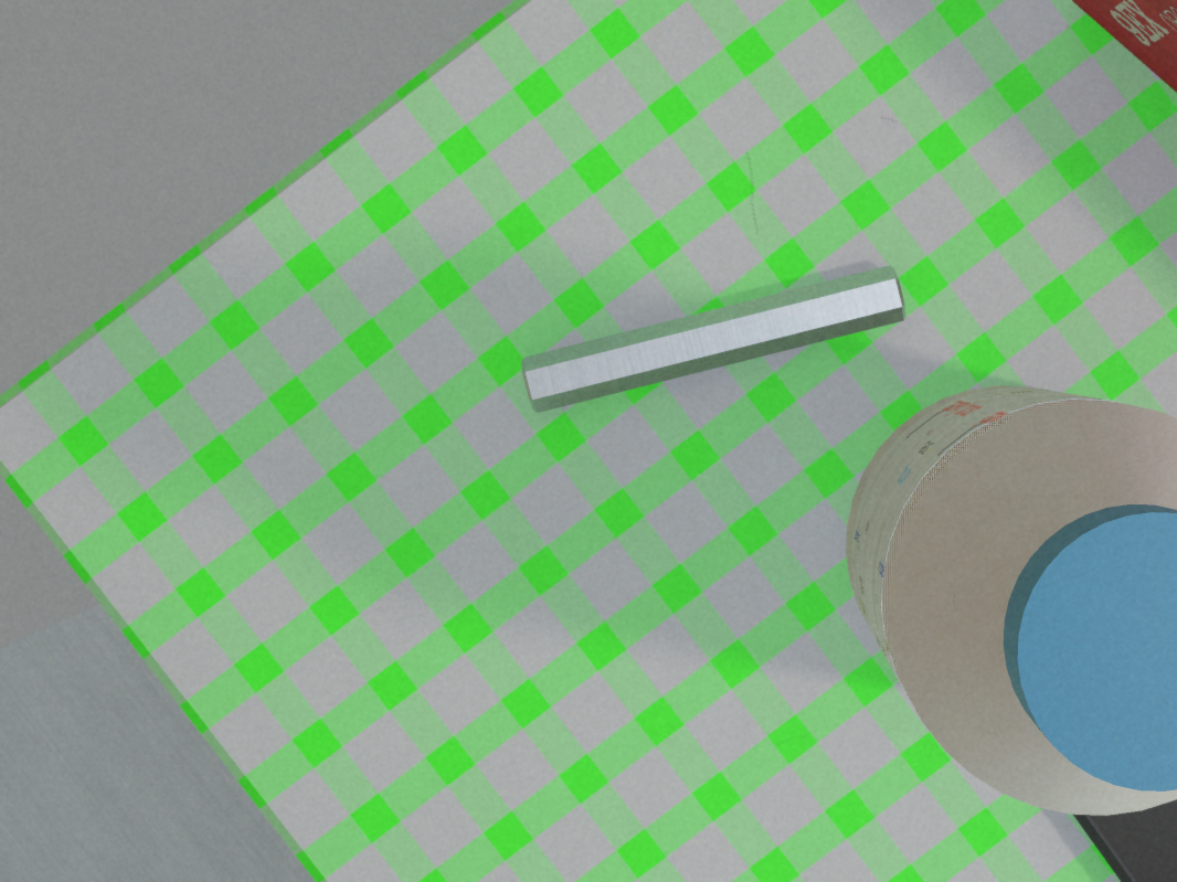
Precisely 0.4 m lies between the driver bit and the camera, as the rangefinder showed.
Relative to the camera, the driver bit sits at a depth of 0.4 m.
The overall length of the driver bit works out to 0.06 m.
